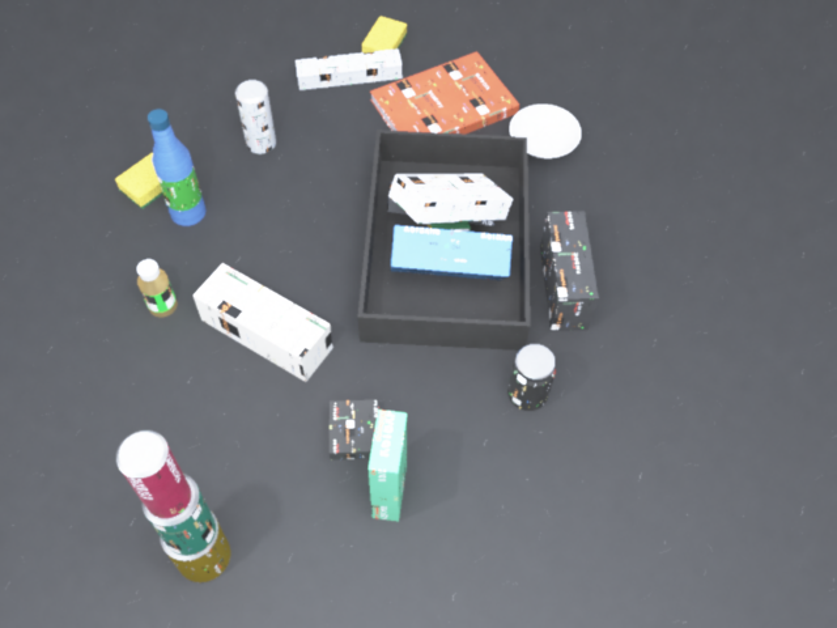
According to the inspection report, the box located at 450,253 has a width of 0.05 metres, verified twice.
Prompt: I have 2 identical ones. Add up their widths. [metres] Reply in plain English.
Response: That comes to 0.1 metres.

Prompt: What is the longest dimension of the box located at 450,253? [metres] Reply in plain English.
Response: 0.13 metres end to end.

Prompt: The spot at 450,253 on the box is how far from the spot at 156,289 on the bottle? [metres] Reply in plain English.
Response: It comes to 0.33 metres.

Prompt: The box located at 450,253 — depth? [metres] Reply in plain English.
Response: 1.03 metres.

